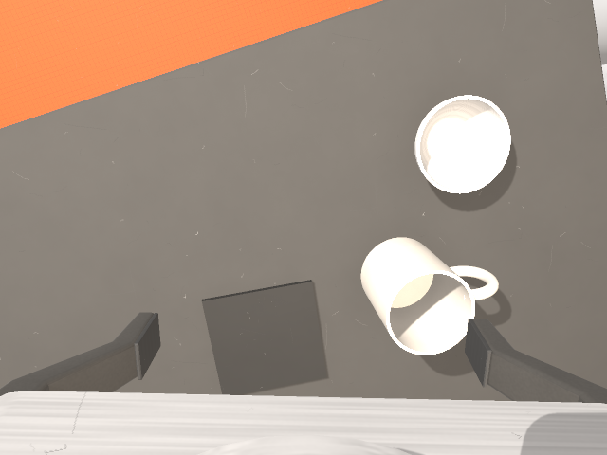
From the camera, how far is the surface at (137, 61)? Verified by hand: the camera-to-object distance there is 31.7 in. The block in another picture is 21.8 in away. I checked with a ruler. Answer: 31.7 in
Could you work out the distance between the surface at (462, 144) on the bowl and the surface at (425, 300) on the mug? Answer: approximately 4.5 in
